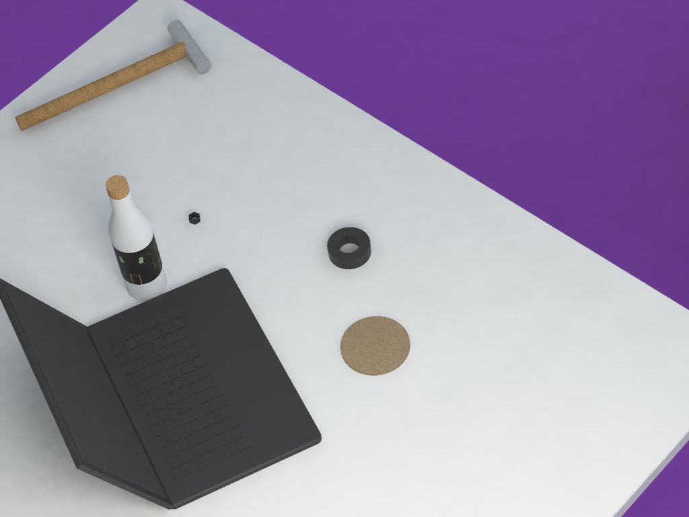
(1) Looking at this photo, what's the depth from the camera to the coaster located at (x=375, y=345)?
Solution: ~8.2 ft
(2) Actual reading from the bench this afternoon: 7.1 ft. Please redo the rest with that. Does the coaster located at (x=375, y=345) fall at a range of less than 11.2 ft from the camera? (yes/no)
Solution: yes
